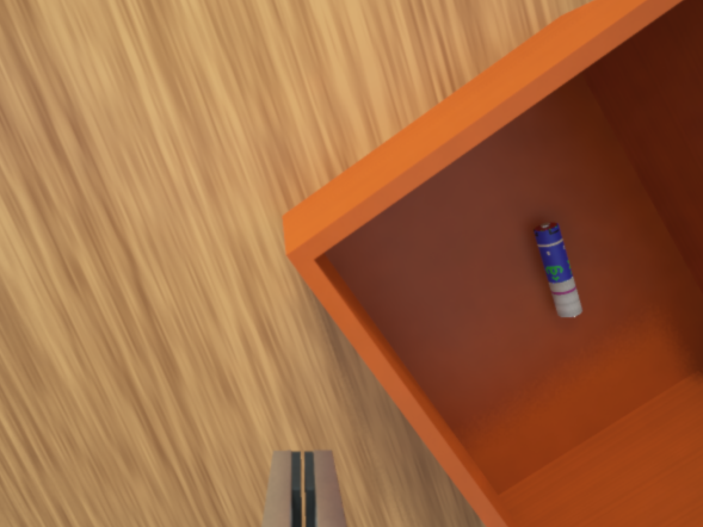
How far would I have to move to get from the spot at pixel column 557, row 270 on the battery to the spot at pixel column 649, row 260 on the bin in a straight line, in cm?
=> 5.1 centimeters
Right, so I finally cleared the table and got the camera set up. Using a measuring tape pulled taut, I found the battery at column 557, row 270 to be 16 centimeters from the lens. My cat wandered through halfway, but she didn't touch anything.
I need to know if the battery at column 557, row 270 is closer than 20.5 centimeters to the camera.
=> yes
